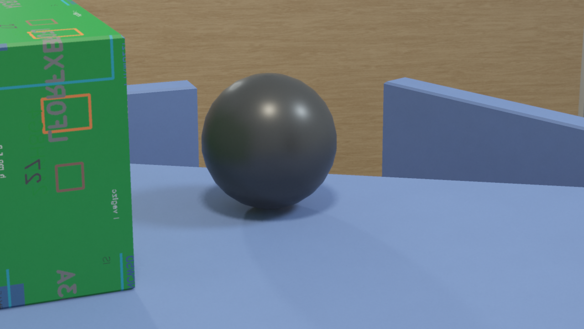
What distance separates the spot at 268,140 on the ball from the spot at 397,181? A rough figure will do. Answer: 7 cm.
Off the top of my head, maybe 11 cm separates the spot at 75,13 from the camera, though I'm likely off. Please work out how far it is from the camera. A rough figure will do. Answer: 35 cm.
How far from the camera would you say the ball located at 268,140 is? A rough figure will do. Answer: 38 cm.
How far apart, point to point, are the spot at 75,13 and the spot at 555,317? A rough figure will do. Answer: 15 cm.
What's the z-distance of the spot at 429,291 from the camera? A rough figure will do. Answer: 34 cm.
